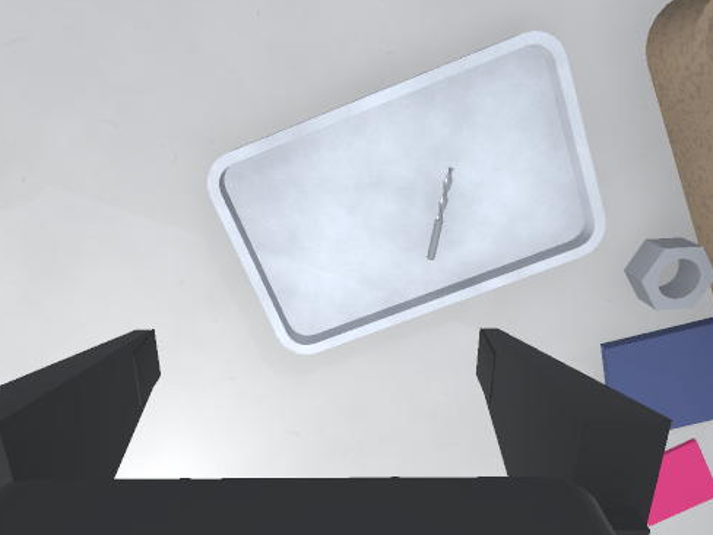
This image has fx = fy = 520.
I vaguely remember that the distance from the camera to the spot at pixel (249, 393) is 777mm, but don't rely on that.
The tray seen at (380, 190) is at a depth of 302mm.
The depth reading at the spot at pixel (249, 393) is 345mm.
